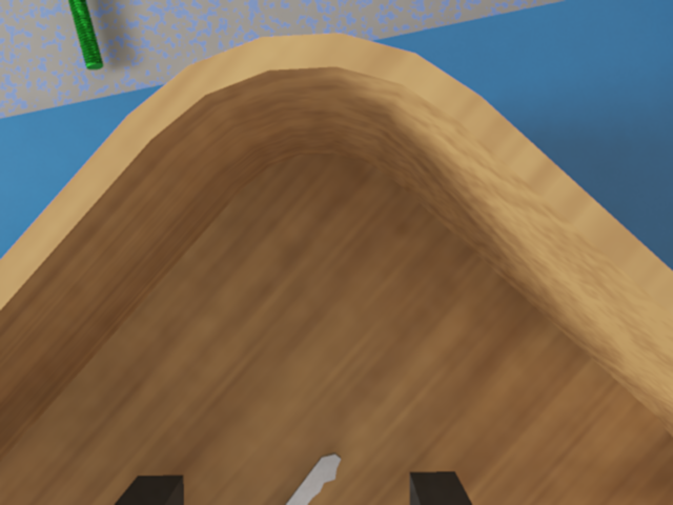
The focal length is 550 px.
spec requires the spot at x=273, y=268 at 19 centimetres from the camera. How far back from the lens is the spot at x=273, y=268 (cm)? Approximately 15.9 centimetres.
